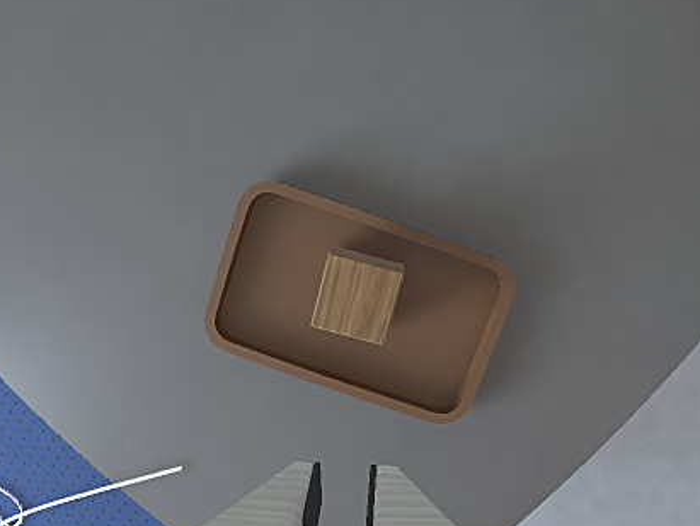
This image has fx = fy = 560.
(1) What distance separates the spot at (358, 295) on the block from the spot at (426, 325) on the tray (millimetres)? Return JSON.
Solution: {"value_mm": 71}
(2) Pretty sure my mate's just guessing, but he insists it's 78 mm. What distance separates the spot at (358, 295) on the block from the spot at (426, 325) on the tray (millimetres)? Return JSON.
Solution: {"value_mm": 71}
